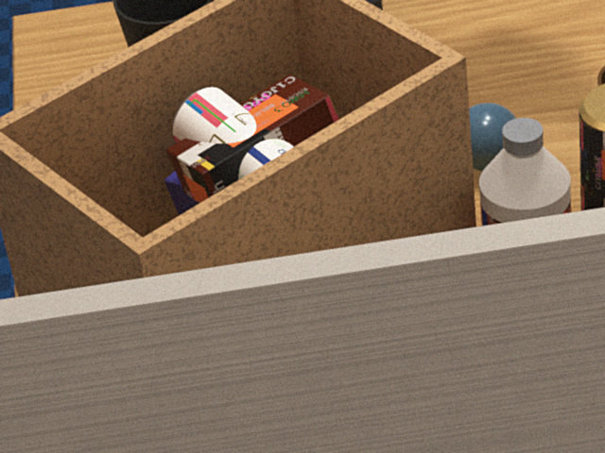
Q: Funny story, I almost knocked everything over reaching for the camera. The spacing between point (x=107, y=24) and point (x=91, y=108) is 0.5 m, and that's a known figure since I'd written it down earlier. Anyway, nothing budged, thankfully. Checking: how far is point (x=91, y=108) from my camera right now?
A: About 1.69 m
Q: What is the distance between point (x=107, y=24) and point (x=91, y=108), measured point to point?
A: 0.5 m
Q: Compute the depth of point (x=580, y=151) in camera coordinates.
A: About 1.78 m
